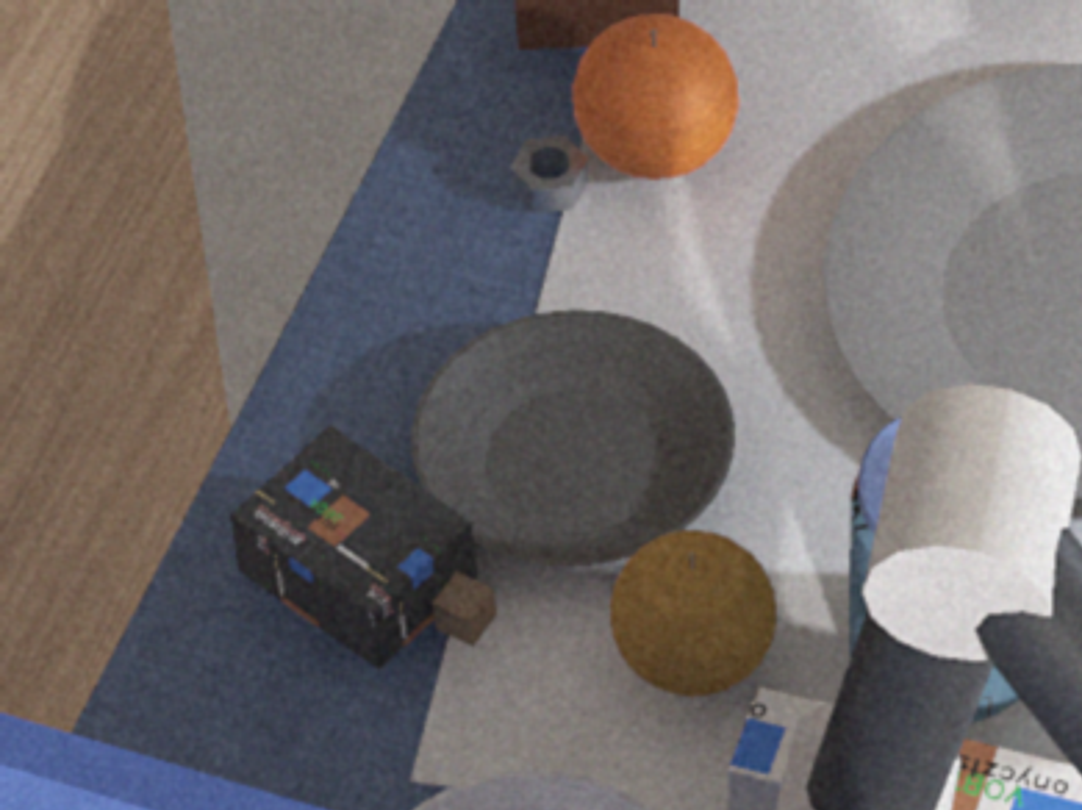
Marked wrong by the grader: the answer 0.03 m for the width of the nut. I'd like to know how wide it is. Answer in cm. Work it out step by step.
Distance from the camera ≈ 244.5 cm
Opposite edges: (511, 174), (586, 174)
Span in pixels = 586 - 511 = 75 px
Focal length ≈ 5160 px
True span = distance from the camera * span in pixels / focal length = 244.5 * 75 / 5160 = 3.6 cm
